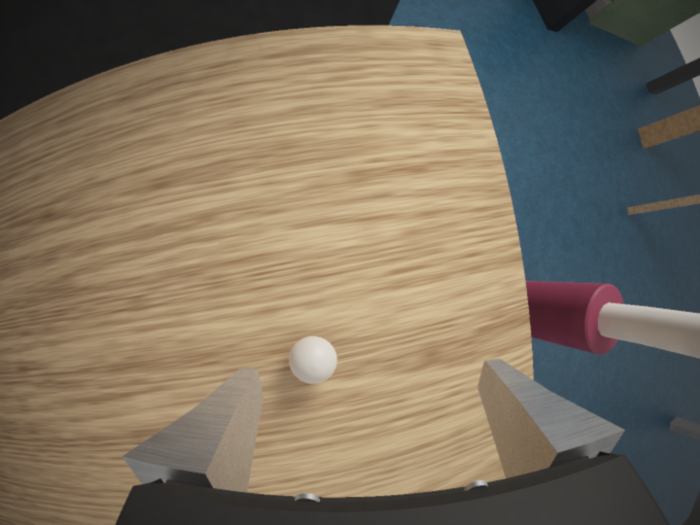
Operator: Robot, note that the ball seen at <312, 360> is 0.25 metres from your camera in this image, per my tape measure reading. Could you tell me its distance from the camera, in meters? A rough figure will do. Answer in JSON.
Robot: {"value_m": 0.25}
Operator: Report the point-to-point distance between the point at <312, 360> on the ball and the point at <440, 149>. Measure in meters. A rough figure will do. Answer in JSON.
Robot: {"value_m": 0.23}
